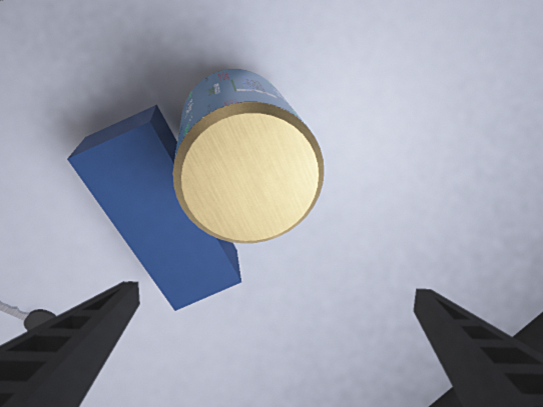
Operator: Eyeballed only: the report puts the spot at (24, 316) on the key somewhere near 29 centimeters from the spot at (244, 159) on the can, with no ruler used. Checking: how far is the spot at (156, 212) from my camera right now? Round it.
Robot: 27 centimeters
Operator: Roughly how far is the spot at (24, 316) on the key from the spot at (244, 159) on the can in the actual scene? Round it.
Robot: 26 centimeters
